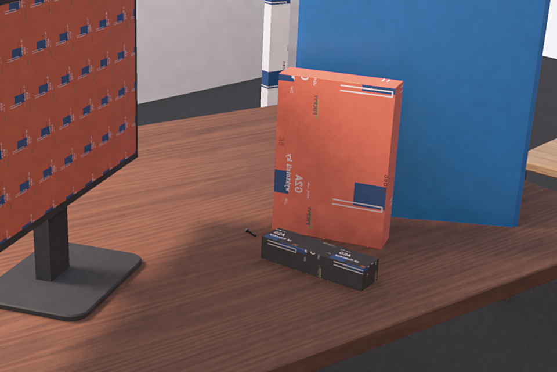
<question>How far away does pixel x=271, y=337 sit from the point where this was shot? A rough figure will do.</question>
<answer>120 cm</answer>
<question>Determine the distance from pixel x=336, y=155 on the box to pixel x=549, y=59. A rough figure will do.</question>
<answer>527 cm</answer>
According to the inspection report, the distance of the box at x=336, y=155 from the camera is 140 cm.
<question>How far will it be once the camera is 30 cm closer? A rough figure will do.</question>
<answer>110 cm</answer>
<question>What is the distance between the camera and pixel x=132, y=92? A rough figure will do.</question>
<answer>140 cm</answer>
